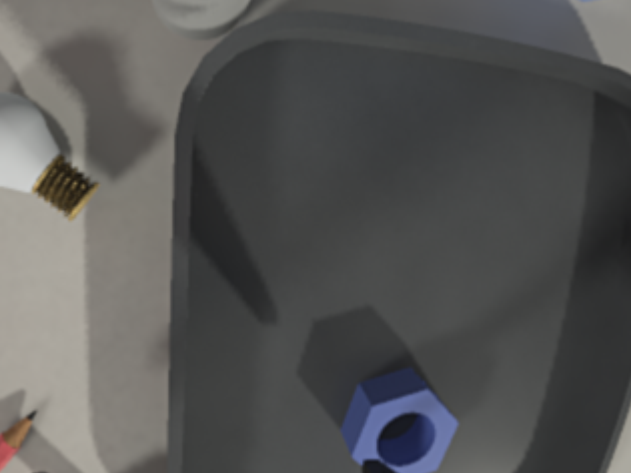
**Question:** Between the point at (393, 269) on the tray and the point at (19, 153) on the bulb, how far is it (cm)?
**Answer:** 11.6 cm

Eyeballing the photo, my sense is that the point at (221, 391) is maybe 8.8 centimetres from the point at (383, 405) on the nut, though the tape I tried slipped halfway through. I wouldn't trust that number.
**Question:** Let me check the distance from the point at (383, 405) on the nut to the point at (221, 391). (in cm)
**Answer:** 5.2 cm

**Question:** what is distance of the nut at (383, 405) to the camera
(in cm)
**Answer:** 17.4 cm

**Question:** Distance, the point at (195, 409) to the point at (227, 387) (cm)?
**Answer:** 1.3 cm

